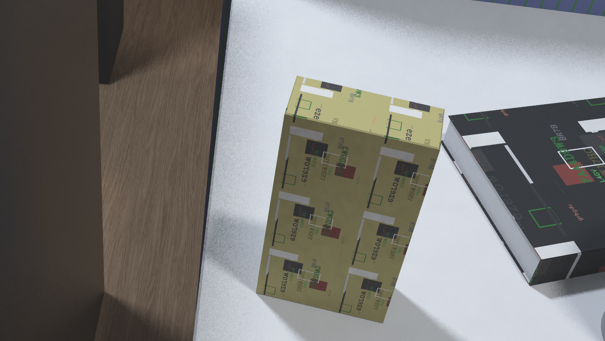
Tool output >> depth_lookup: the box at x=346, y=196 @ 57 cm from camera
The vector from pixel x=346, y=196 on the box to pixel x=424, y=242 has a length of 16.3 cm.
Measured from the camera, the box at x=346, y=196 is 57 cm away.
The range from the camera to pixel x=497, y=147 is 76.2 cm.
